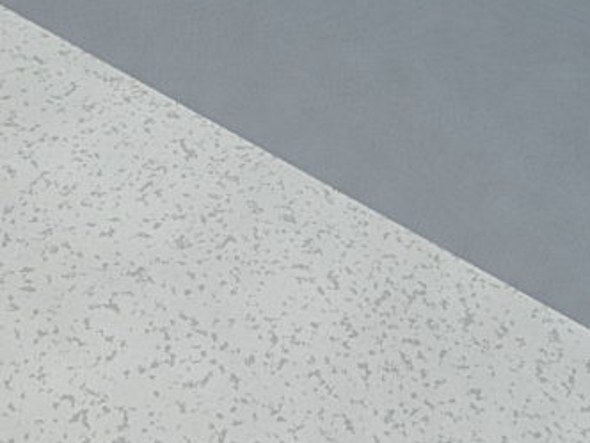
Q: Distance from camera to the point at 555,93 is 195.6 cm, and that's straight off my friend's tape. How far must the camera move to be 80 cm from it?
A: 115.6 cm
